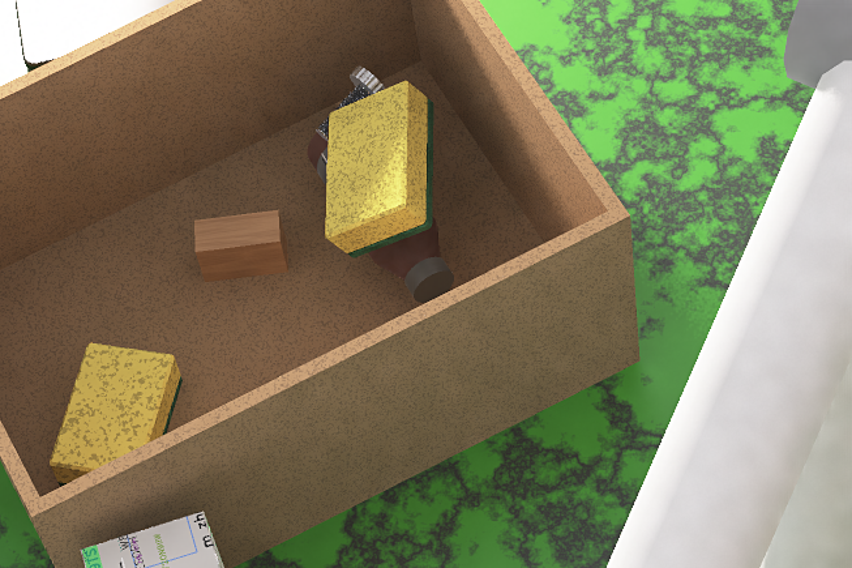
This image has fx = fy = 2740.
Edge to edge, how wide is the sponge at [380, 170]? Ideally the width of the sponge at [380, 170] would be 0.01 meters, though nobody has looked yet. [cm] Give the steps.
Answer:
Depth ≈ 178.8 cm
Endpoints: (328, 169), (432, 169)
Size in pixels = 432 − 328 = 104 px
Physical size = depth × size in pixels ÷ focal length = 178.8 × 104 ÷ 2740 = 6.8 cm
